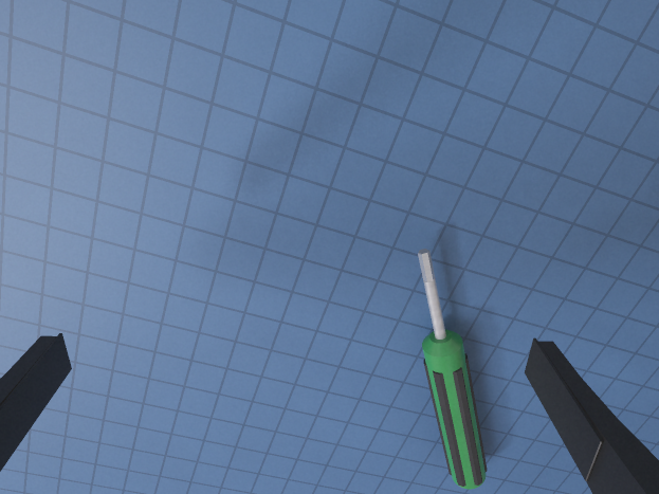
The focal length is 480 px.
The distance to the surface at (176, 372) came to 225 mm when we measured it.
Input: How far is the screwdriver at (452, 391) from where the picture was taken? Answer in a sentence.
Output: Measured from the camera, the screwdriver at (452, 391) is 212 mm away.
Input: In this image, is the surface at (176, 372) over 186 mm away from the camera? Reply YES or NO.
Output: YES
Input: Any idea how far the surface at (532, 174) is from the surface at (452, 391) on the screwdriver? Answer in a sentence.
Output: The 3D distance between the surface at (452, 391) on the screwdriver and the surface at (532, 174) comes to 100 mm.
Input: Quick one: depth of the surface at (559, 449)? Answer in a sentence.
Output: The surface at (559, 449) is at a depth of 259 mm.
